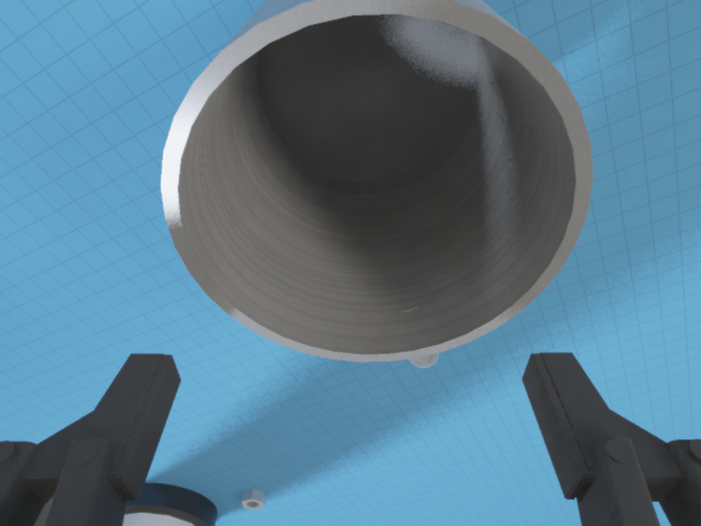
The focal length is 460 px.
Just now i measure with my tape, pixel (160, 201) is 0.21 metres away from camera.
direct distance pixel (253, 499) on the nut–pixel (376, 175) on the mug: 0.312 metres
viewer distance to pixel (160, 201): 0.21 metres
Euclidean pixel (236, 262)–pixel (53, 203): 0.143 metres
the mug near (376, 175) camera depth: 0.196 metres
